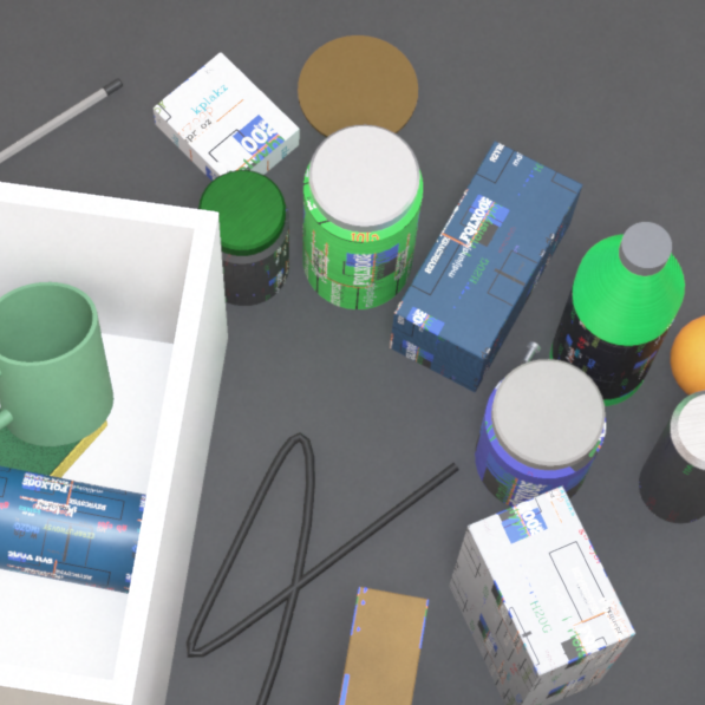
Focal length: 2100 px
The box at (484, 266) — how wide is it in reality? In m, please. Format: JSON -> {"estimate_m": 0.07}
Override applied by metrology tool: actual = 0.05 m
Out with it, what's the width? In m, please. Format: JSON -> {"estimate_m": 0.05}
